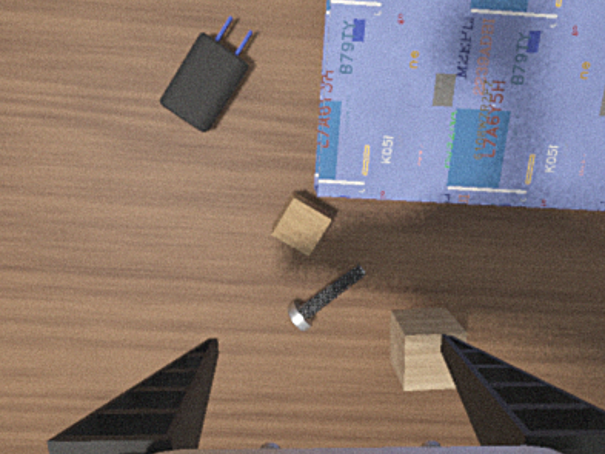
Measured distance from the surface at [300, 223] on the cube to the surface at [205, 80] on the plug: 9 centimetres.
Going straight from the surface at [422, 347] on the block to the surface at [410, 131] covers 12 centimetres.
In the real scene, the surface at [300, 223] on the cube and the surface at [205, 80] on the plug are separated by 9 centimetres, point to point.
